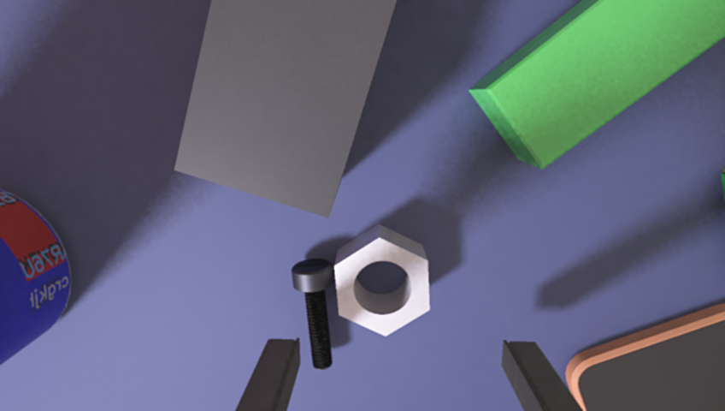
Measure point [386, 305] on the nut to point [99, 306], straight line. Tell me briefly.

Point [386, 305] on the nut and point [99, 306] are 11.4cm apart.

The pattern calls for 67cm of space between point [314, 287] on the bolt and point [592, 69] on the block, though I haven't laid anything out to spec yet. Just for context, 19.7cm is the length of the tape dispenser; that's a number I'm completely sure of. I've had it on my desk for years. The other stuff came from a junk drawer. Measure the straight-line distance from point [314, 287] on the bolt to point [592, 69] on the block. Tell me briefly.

The distance from point [314, 287] on the bolt to point [592, 69] on the block is 11.2cm.

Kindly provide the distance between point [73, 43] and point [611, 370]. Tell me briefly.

Taking depth into account, point [73, 43] and point [611, 370] are 23cm apart.

